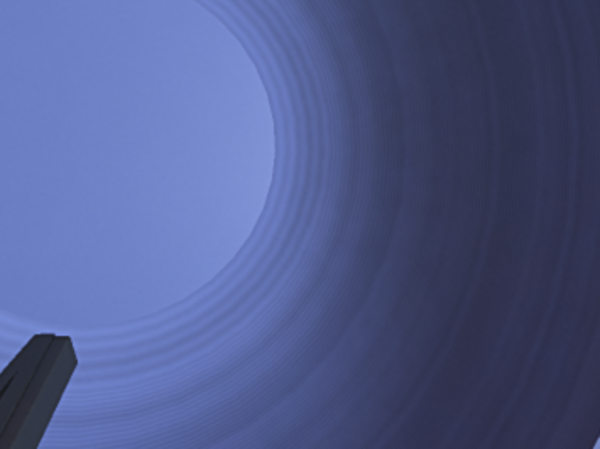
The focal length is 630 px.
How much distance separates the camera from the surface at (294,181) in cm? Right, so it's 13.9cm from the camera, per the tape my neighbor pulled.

13.9cm

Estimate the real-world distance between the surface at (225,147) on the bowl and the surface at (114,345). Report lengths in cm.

4.6cm

